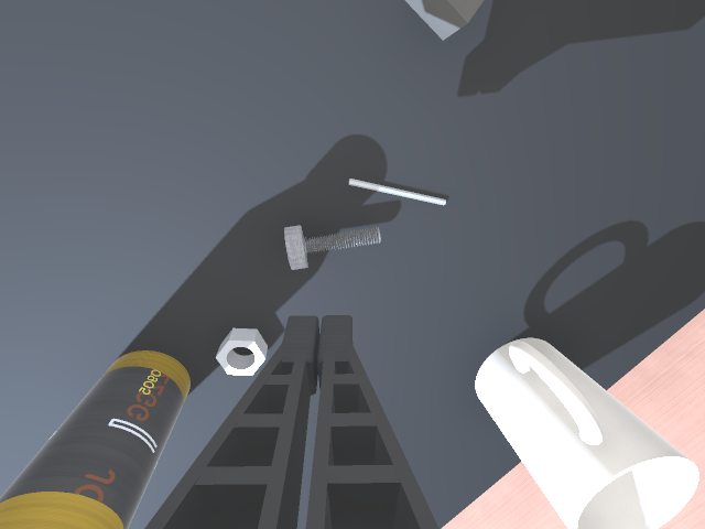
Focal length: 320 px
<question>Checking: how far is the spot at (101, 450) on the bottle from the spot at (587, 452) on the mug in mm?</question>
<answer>233 millimetres</answer>
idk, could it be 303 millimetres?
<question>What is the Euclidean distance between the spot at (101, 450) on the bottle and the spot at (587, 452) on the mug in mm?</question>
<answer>233 millimetres</answer>
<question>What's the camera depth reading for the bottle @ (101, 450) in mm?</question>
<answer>138 millimetres</answer>
